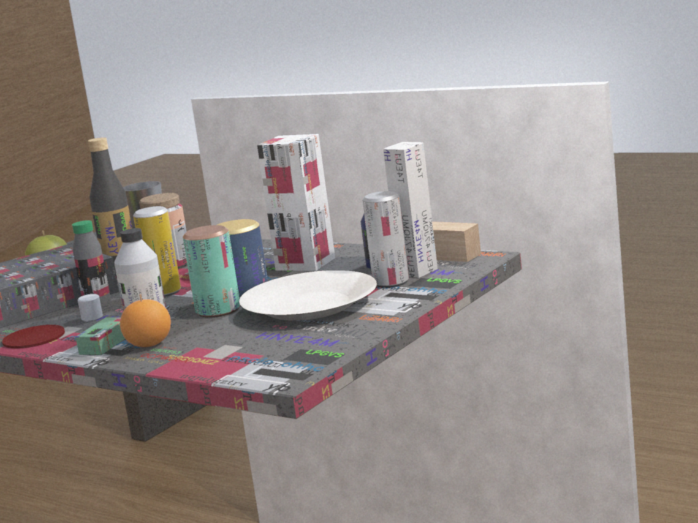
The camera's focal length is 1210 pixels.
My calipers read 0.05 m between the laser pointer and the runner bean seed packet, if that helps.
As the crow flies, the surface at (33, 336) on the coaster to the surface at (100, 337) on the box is 0.16 m.
